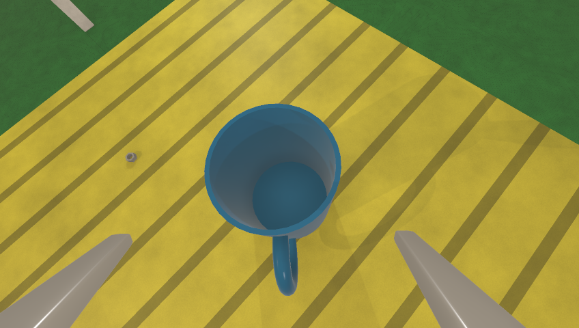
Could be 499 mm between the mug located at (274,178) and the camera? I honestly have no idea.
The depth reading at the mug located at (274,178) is 247 mm.
